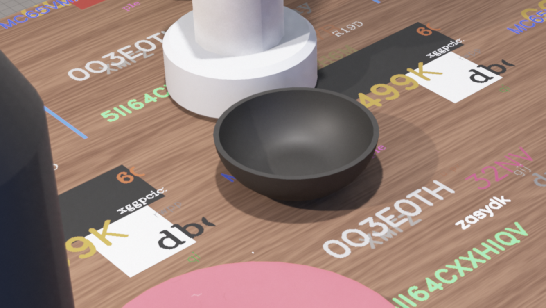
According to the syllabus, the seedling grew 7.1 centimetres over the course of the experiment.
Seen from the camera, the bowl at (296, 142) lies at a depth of 76.6 centimetres.
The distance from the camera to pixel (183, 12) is 90.6 centimetres.
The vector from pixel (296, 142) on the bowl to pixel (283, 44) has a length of 6.6 centimetres.
